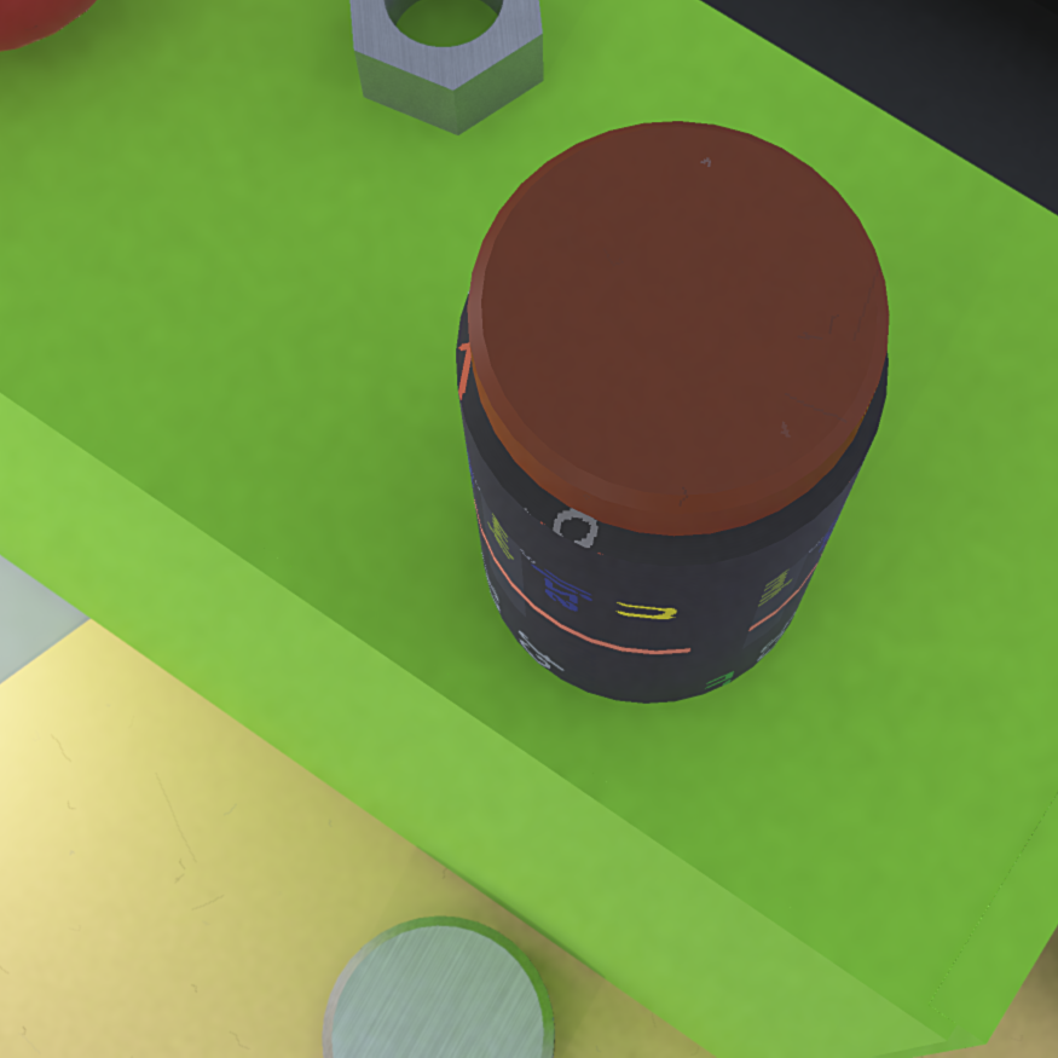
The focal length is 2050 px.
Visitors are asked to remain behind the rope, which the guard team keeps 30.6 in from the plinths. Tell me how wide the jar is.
2.4 in.

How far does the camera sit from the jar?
11.1 in.

